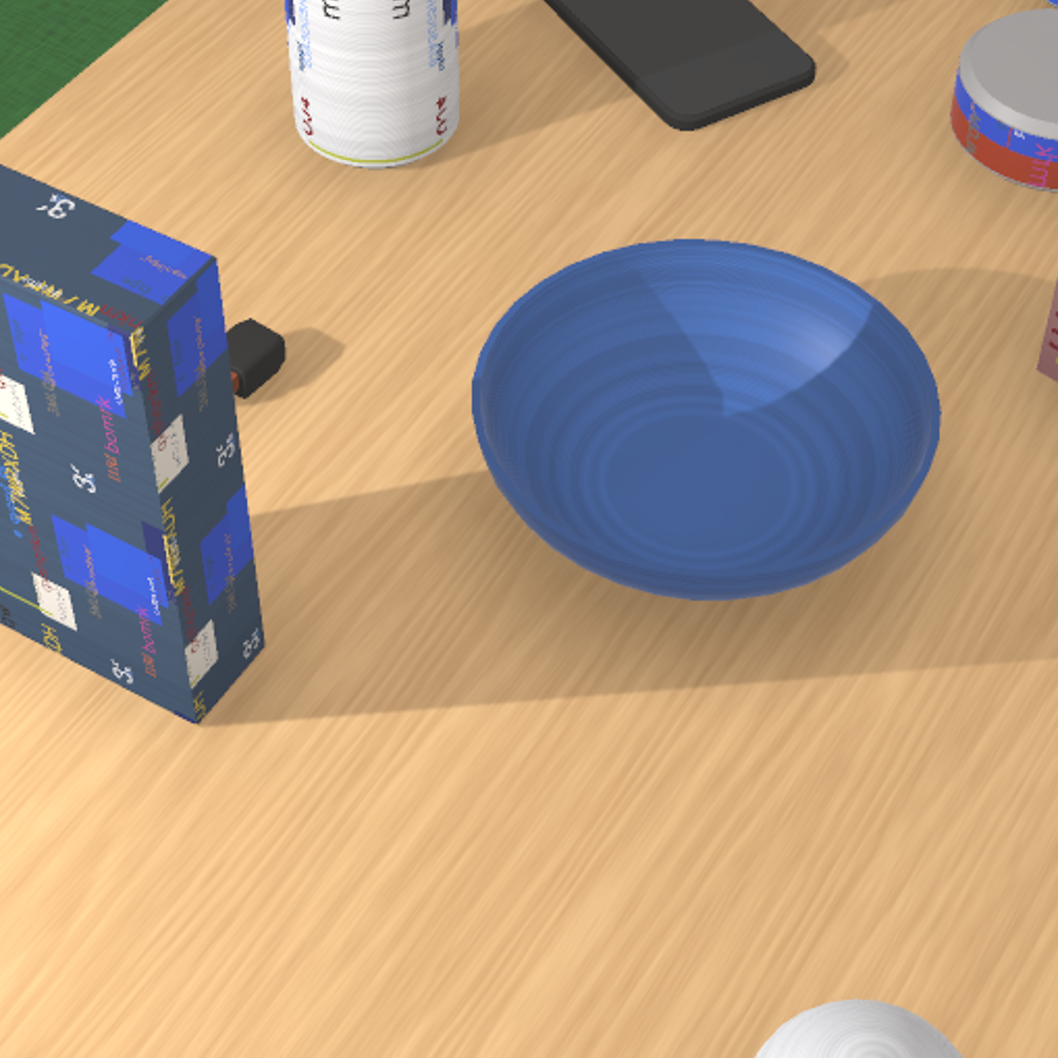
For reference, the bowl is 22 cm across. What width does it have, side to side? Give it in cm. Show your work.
Actual size = 22.0 cm, as given
No estimate is needed, so the answer is 22.0 cm.
